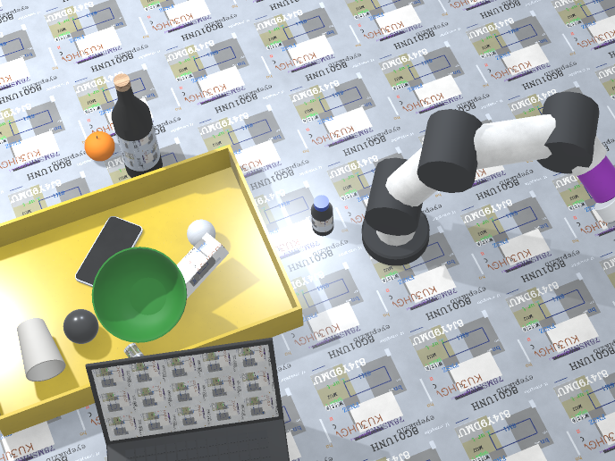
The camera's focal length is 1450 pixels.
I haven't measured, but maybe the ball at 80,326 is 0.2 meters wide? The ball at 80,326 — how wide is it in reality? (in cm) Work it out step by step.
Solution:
Depth ≈ 274.0 cm
Opposite edges: (63, 326), (97, 326)
Size in pixels = 97 - 63 = 34 px
Actual size = depth · size in pixels / focal length = 274.0 · 34 / 1450 = 6.4 cm
